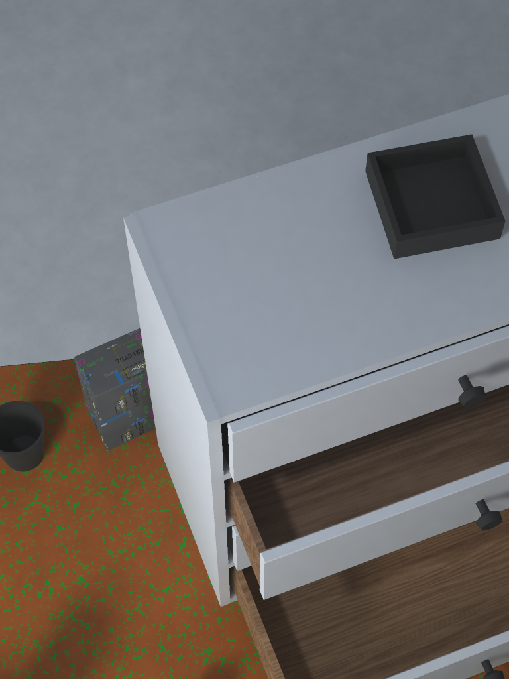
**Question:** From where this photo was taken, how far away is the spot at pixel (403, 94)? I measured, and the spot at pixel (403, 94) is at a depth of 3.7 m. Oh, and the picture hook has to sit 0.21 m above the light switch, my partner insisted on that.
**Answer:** 3.7 m

